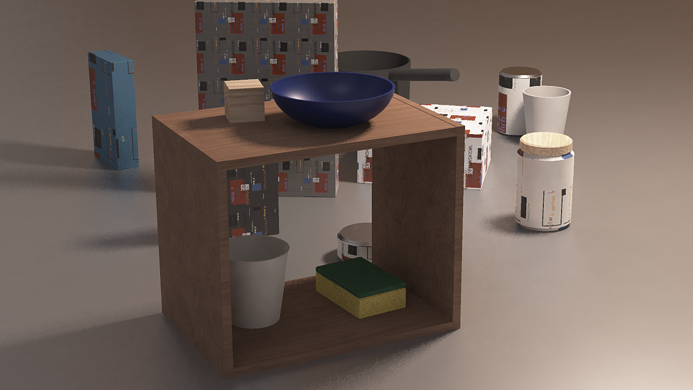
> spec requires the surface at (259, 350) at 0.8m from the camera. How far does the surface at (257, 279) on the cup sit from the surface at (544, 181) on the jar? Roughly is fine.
0.5m
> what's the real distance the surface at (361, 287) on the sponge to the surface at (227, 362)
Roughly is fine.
0.2m
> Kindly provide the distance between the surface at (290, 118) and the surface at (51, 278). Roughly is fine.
0.4m
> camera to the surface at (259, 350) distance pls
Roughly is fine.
1.5m
